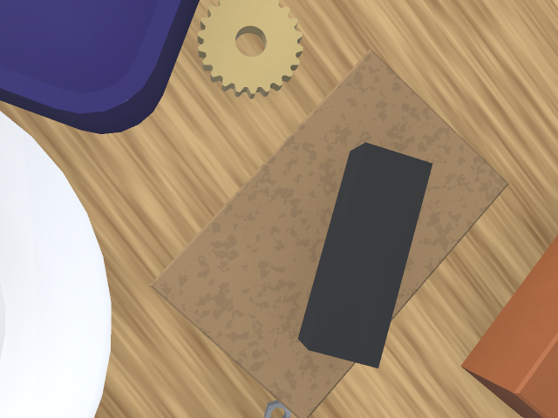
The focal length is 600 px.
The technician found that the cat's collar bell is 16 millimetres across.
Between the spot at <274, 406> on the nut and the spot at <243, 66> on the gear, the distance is 137 millimetres.
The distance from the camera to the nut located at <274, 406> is 243 millimetres.
